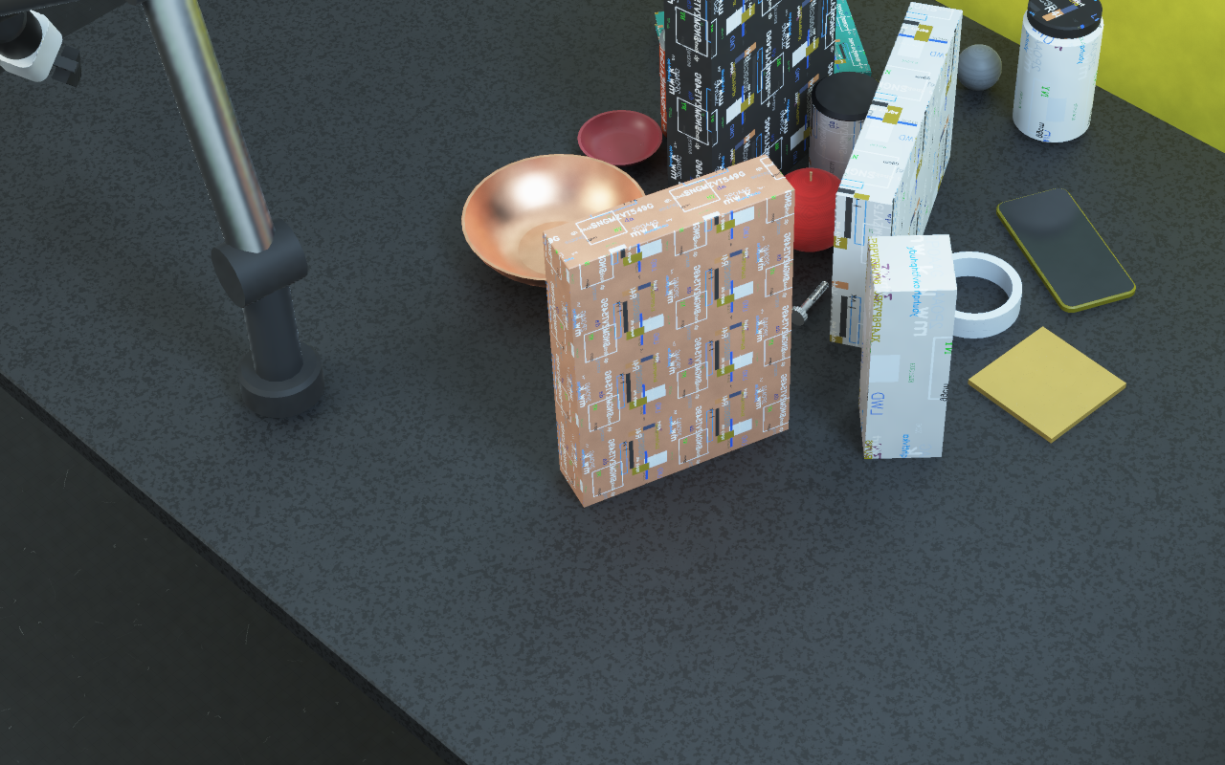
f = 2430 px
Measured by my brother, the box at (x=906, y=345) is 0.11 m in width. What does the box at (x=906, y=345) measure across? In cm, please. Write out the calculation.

Physical span = 11.0 cm, as given
So the width is 11.0 cm.
